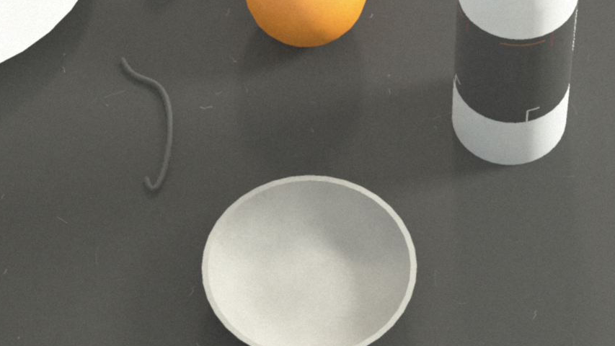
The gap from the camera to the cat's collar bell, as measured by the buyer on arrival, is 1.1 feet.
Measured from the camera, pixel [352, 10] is 5.2 feet away.
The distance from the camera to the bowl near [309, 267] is 5.1 feet.
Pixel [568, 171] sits 5.2 feet from the camera.
